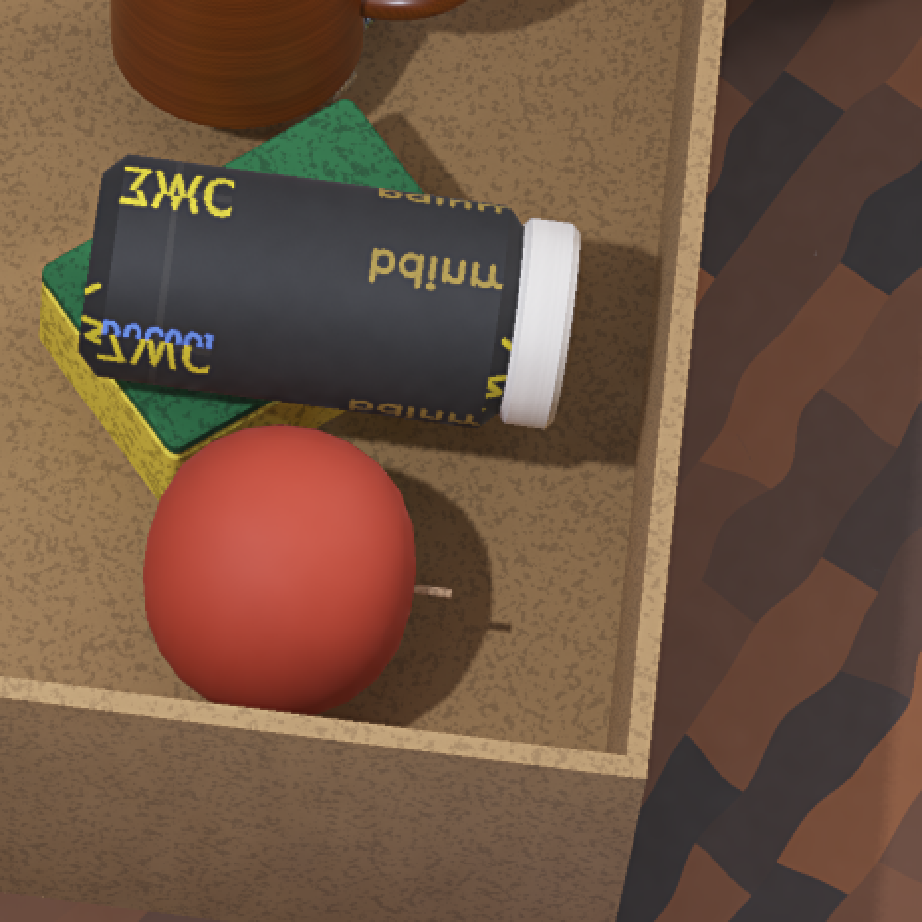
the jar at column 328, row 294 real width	0.06m
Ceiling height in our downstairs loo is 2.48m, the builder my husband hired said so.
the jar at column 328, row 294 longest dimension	0.13m
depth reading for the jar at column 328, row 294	1.98m
